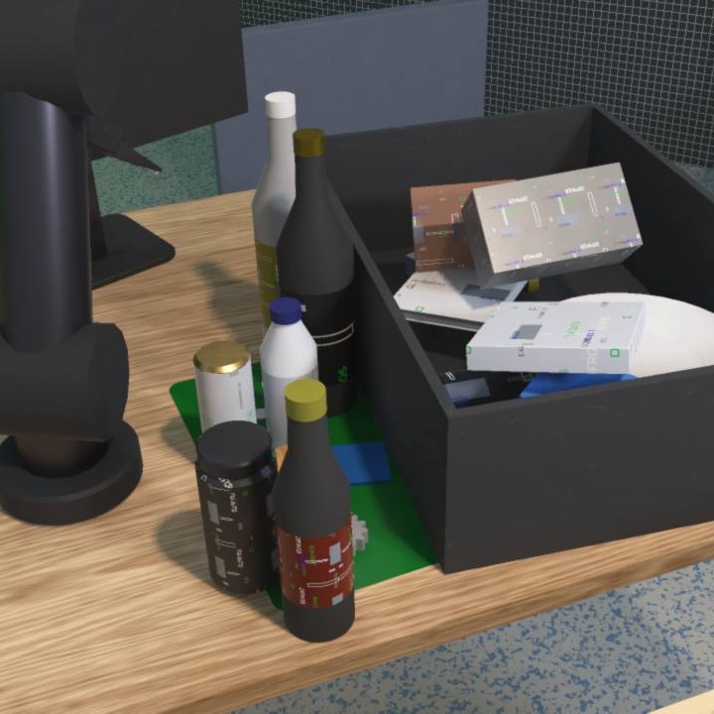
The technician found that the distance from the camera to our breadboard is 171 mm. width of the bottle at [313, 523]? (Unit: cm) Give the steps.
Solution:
Depth ≈ 81.6 cm
Edges: (274, 512), (350, 509)
Apparent span = √((350 − 274)² + (512 − 509)²) = 76 px
Focal length ≈ 1080 px
Physical span = depth × apparent span / focal length = 81.6 × 76 / 1080 = 5.7 cm
